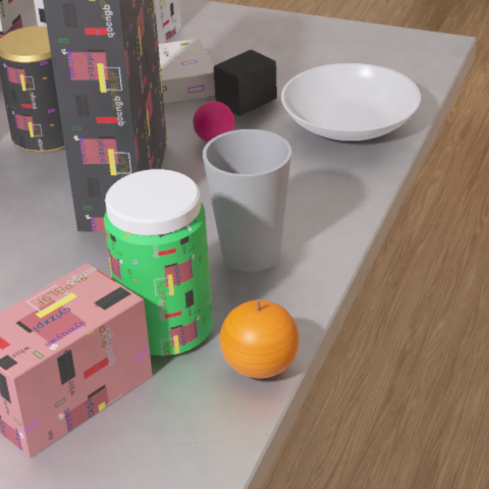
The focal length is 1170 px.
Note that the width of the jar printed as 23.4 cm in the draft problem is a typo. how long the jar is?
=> 14.7 cm
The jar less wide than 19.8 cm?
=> yes
